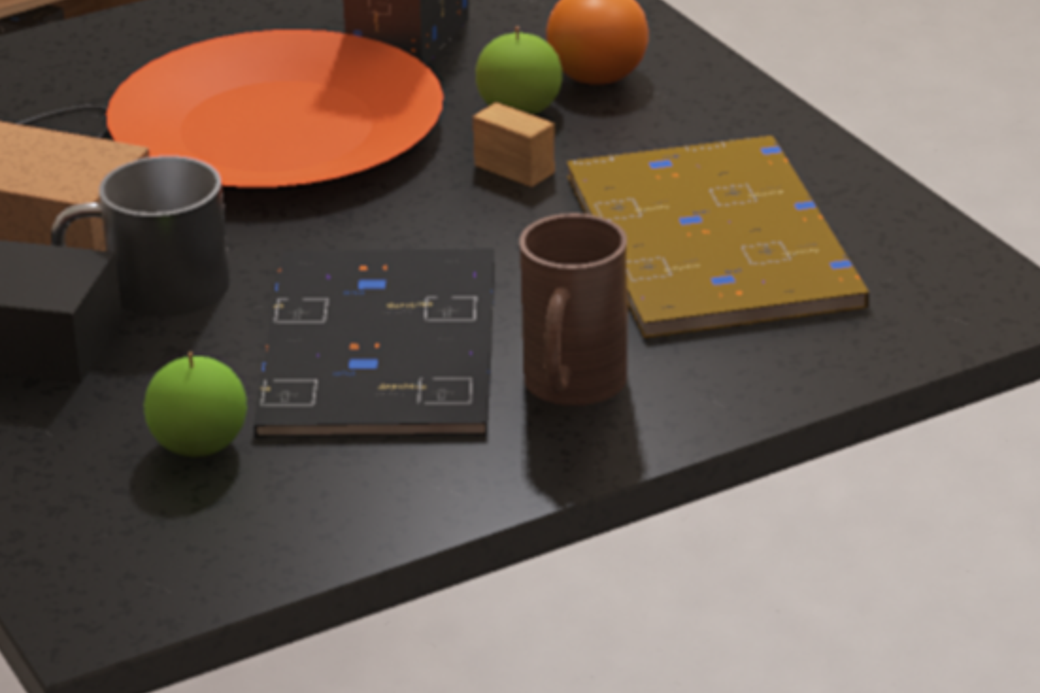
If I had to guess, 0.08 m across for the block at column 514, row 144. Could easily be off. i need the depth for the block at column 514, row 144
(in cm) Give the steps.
Actual size: about 6.3 cm
Edge pixels: (474, 130), (554, 159)
Size in pixels = sqrt((554 - 474)^2 + (159 - 130)^2) = 85 px
Focal length: about 2920 px
Depth = focal length * actual size / size in pixels = 2920 * 6.3 / 85 = 216.4 cm
